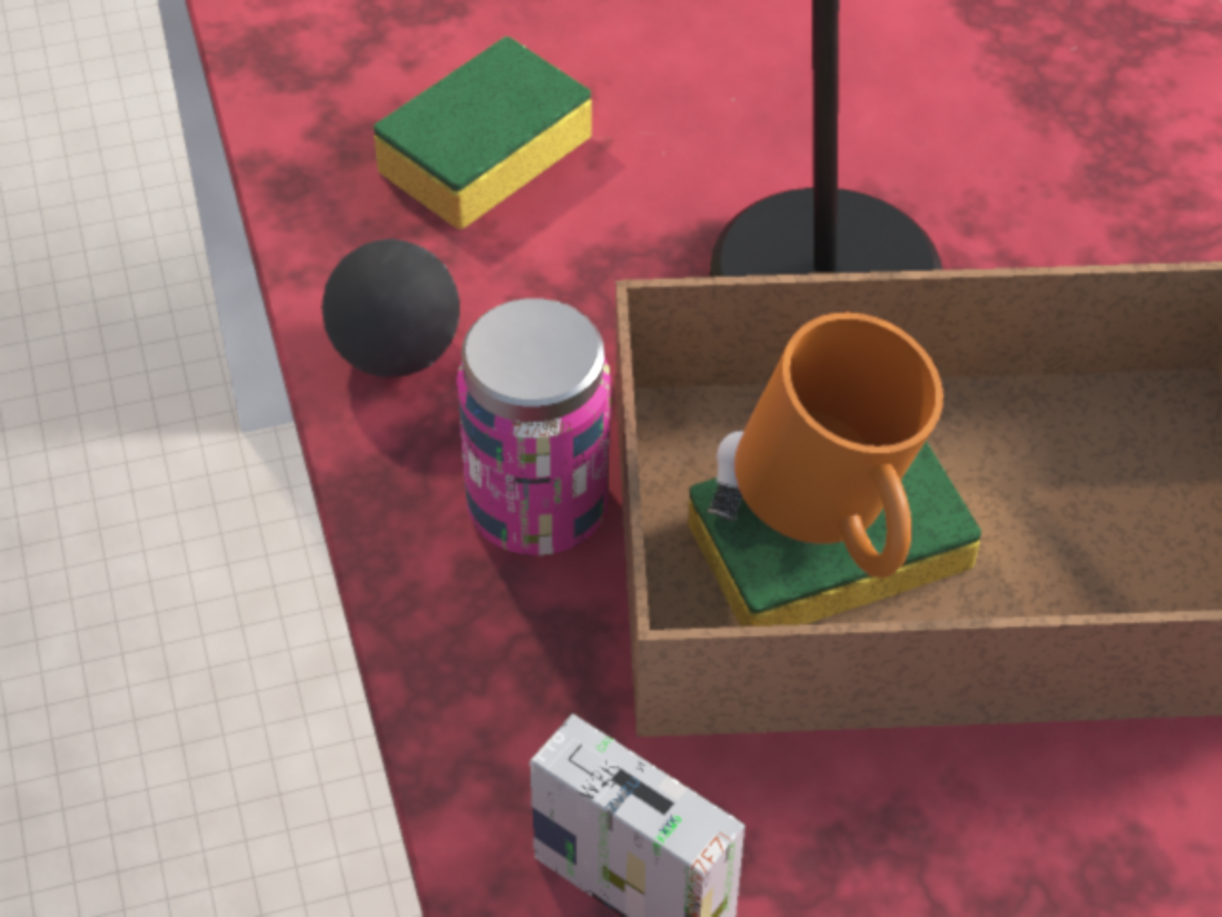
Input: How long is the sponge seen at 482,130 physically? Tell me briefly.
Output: Estimated 0.105 m.
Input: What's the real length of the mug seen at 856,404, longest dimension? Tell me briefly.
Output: 0.1 m.
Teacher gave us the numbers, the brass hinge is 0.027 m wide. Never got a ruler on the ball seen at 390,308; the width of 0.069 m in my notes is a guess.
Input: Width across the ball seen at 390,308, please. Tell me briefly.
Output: 0.065 m or so.
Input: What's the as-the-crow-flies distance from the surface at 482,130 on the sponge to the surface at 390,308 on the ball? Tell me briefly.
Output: 0.152 m
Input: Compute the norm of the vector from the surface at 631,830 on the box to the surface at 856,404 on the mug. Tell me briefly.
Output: Straight line: 0.238 m.
